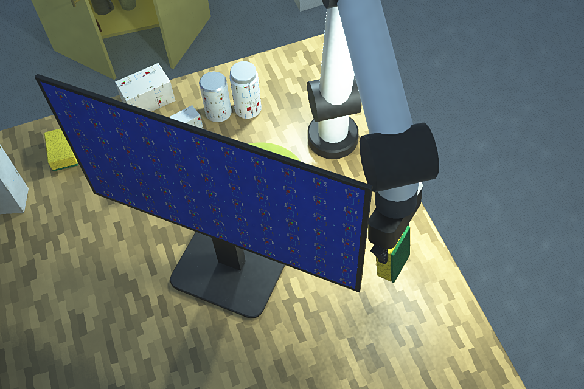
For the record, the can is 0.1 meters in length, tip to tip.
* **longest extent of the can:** 0.1 meters
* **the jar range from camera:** 1.3 meters
